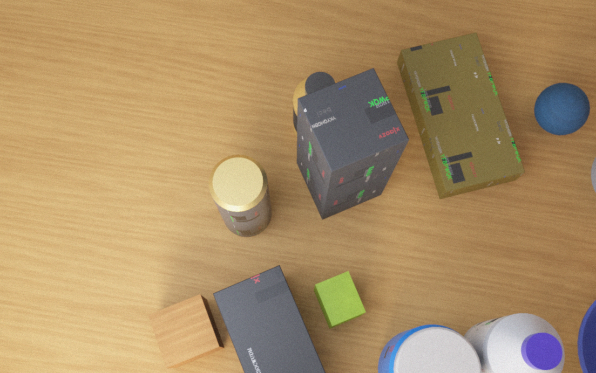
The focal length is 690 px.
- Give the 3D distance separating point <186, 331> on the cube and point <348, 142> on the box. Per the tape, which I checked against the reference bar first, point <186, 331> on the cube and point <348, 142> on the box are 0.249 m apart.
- 0.249 m
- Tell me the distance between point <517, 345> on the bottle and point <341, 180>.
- 0.205 m
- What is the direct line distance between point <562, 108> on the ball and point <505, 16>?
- 0.15 m
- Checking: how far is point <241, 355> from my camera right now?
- 0.633 m
